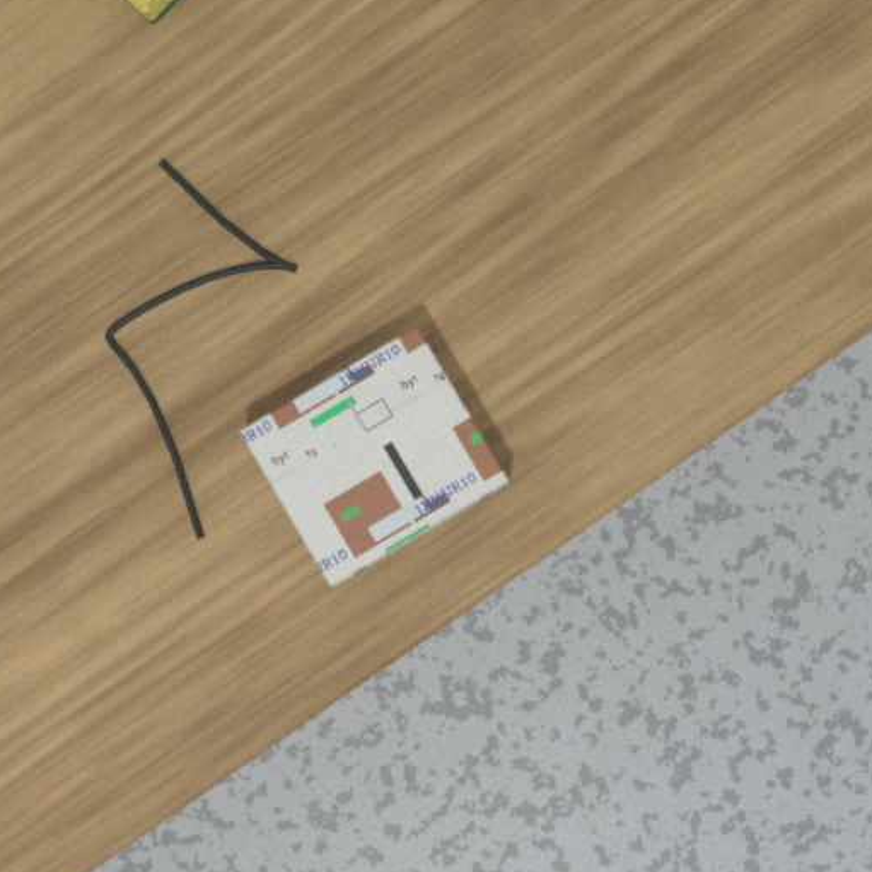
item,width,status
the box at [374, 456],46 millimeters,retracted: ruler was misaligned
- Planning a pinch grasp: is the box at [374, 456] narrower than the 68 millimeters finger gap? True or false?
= False
